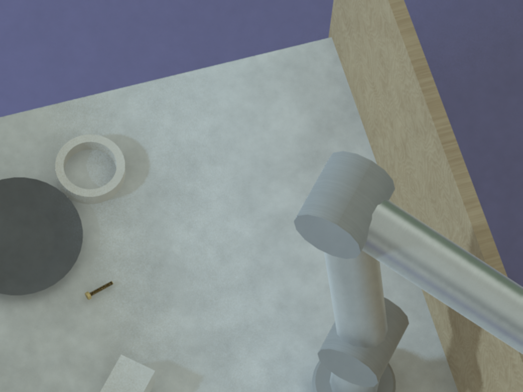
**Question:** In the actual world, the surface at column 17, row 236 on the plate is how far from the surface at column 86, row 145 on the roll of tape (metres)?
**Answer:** 0.17

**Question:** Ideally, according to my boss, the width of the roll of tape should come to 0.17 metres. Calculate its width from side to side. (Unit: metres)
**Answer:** 0.1

